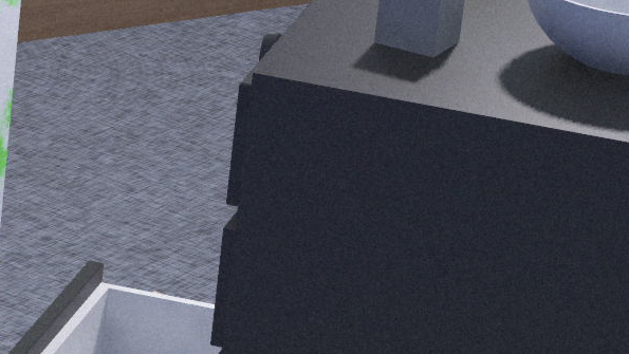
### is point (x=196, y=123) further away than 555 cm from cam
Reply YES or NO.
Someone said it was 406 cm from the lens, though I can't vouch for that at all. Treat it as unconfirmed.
YES

